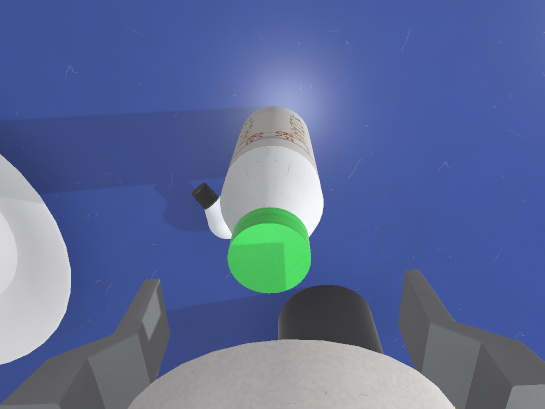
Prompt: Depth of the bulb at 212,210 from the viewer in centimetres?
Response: roughly 28.6 centimeters

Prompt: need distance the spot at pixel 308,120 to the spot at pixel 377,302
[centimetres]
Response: roughly 16.7 centimeters

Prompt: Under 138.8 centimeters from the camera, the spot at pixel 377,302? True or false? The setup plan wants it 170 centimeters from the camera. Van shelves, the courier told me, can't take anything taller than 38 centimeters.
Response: true

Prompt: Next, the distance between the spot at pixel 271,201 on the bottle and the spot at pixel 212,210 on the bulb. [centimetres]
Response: roughly 13.2 centimeters

